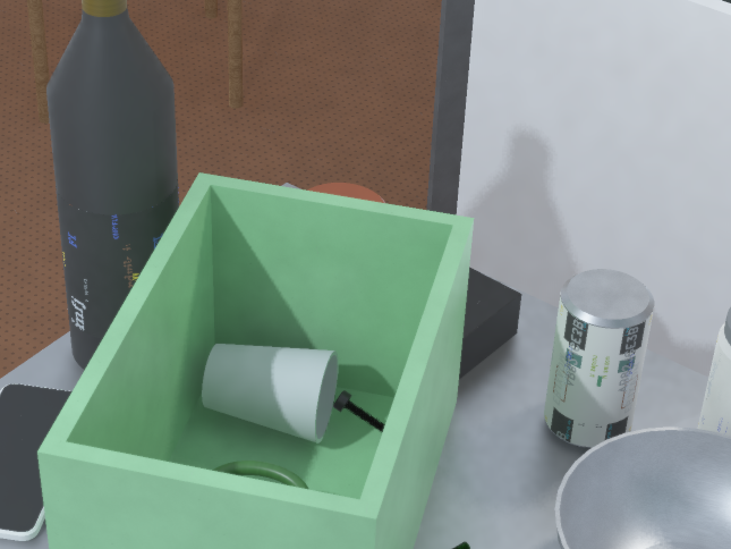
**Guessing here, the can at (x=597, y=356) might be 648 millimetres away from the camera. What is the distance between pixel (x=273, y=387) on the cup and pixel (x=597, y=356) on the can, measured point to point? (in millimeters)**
230 millimetres.

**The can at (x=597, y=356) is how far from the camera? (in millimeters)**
1142 millimetres.

